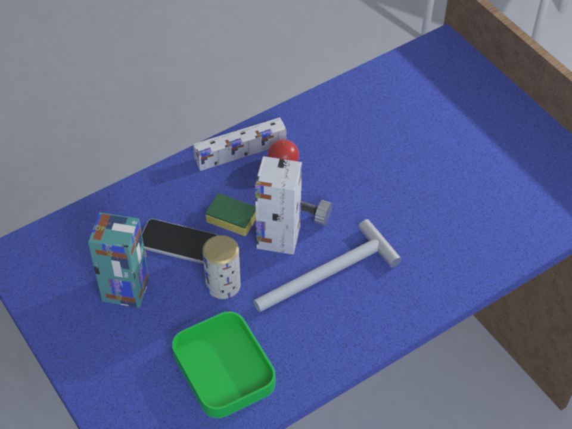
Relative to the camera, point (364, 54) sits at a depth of 373 centimeters.
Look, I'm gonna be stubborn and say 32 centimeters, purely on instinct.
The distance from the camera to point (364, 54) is 373 centimeters.
